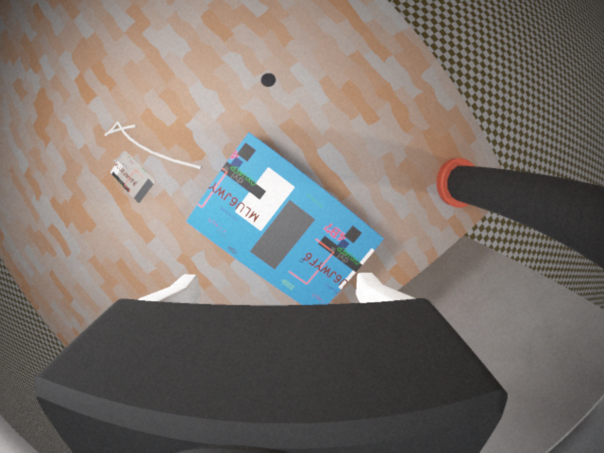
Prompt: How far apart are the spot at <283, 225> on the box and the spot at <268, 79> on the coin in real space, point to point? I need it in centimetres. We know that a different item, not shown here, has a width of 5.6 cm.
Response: 23.9

